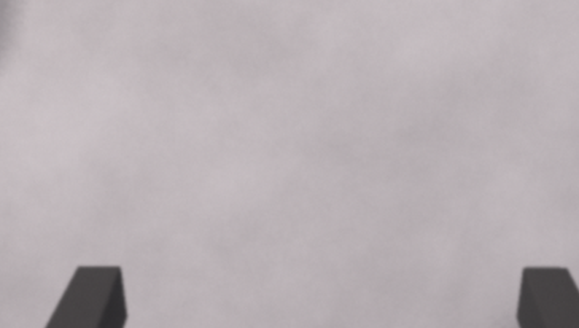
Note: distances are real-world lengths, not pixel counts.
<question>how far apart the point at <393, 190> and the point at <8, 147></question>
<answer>0.127 m</answer>
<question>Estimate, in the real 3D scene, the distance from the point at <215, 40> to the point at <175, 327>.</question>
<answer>0.096 m</answer>
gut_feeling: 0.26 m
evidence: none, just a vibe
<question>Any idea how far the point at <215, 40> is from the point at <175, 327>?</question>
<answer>0.096 m</answer>
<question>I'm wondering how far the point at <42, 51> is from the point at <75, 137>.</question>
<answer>0.03 m</answer>
